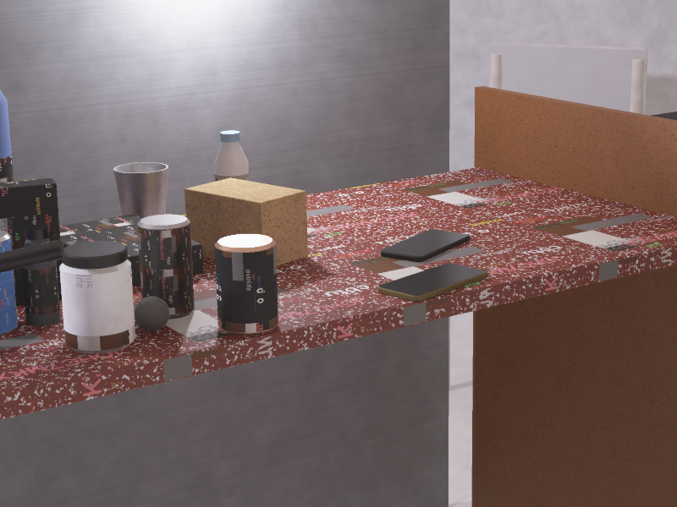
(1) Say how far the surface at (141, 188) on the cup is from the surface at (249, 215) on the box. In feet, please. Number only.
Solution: 0.8
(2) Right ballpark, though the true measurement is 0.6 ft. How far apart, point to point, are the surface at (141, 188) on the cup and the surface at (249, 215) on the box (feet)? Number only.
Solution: 0.6
